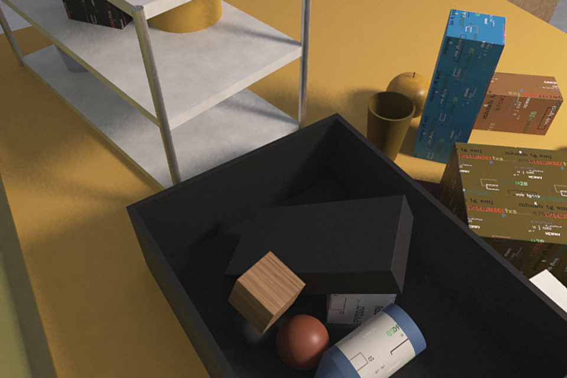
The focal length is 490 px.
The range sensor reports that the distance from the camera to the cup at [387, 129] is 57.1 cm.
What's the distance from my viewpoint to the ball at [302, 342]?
41.6 cm
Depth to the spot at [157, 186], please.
59.7 cm
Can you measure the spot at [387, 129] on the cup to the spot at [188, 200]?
24.5 cm
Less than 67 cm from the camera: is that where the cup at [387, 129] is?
Yes
